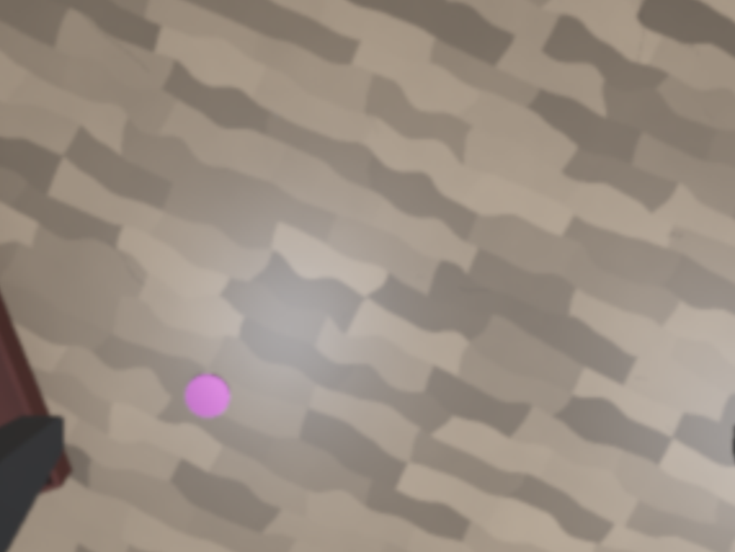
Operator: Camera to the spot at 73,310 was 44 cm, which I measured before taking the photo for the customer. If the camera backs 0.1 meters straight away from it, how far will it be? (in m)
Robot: 0.54
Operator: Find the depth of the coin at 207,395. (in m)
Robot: 0.449
